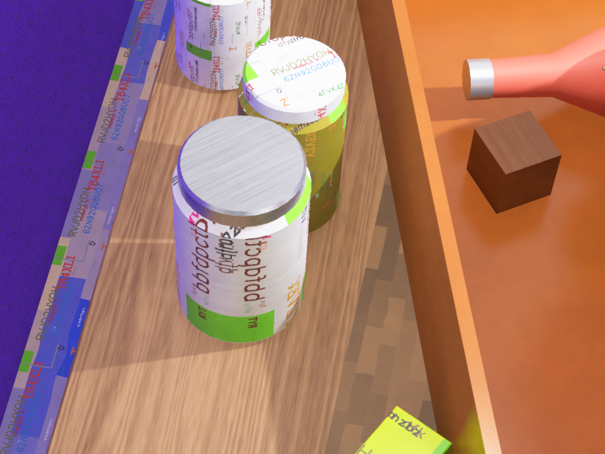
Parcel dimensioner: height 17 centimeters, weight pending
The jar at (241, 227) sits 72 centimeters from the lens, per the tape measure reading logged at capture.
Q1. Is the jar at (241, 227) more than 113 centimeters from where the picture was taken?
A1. no

